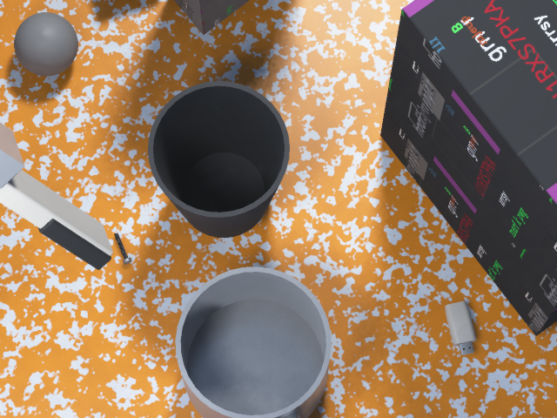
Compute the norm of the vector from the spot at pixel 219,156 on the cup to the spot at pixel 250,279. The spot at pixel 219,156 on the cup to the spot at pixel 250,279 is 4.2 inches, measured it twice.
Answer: 4.2 inches
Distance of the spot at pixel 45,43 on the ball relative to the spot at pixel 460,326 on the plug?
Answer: 12 inches
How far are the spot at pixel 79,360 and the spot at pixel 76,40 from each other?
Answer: 7.8 inches
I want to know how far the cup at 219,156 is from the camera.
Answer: 46.6 inches
